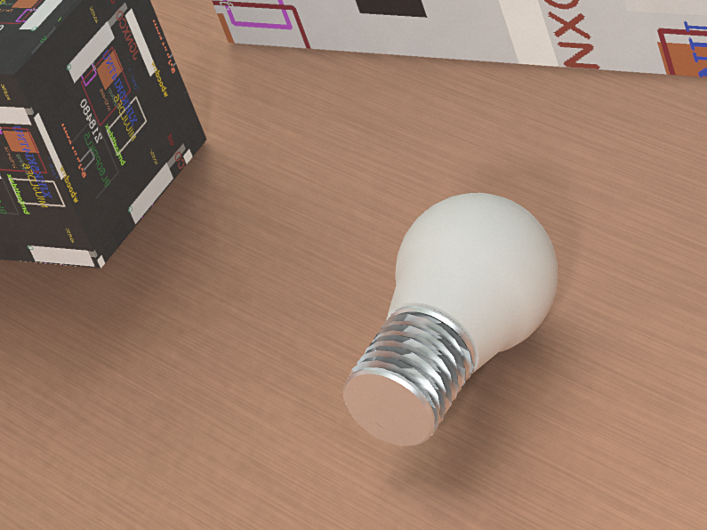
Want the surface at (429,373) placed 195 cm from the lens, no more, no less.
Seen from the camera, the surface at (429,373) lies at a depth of 72 cm.
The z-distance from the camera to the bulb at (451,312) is 73 cm.
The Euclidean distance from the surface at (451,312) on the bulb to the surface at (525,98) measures 14 cm.
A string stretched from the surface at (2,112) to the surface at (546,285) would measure 18 cm.
